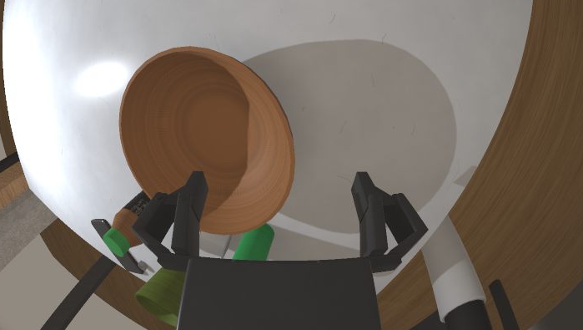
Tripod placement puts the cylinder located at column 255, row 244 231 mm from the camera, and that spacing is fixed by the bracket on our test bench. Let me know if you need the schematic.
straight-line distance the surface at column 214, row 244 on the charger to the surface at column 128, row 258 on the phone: 299 mm
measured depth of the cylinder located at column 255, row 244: 231 mm
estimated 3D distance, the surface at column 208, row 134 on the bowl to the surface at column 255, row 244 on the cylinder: 122 mm
